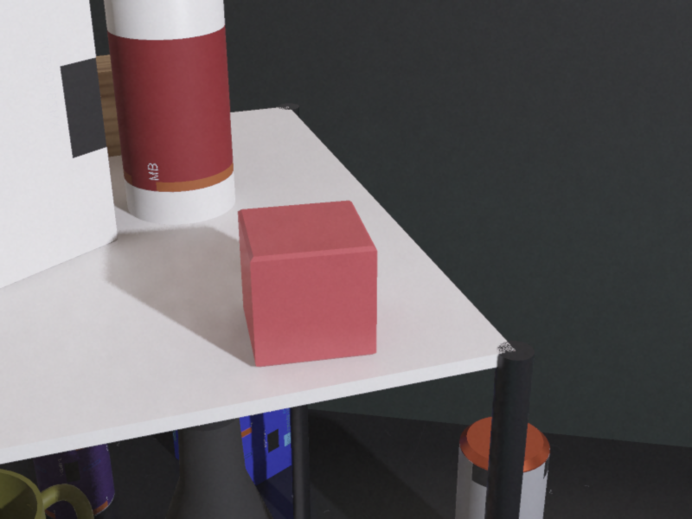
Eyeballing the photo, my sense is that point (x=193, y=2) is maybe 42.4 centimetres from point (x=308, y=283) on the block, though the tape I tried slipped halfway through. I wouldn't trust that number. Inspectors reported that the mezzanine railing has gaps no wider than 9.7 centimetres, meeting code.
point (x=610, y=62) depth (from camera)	97.8 centimetres
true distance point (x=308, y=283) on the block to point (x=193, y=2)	14.1 centimetres
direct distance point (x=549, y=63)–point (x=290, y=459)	48.9 centimetres
